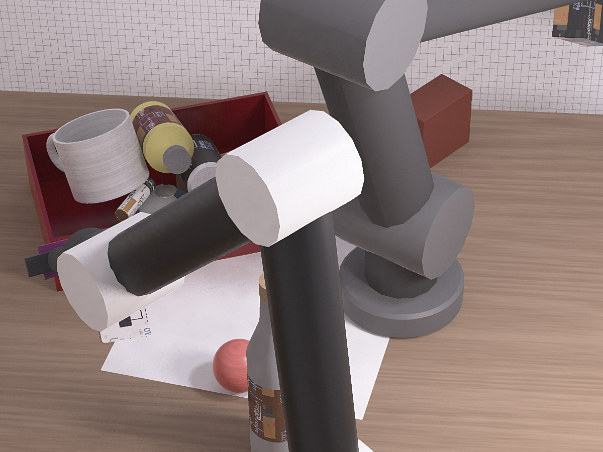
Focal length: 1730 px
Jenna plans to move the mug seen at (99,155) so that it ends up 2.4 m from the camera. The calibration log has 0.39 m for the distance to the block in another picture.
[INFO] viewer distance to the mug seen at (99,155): 1.94 m
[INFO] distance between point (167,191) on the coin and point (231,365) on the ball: 0.29 m
